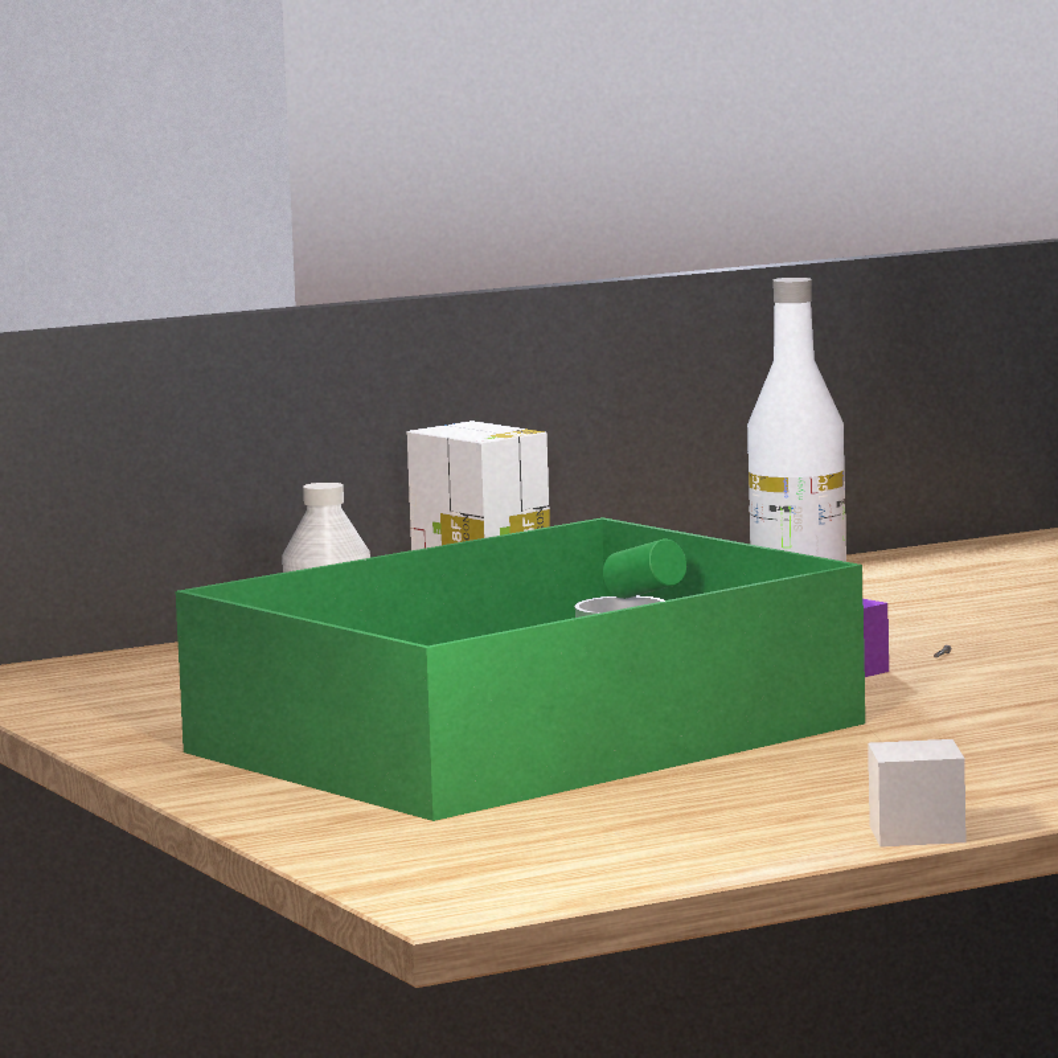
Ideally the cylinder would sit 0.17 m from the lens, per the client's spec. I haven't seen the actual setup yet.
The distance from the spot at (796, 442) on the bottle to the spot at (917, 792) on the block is 0.6 m.
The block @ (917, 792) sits 2.81 m from the camera.
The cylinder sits 3.19 m from the camera.
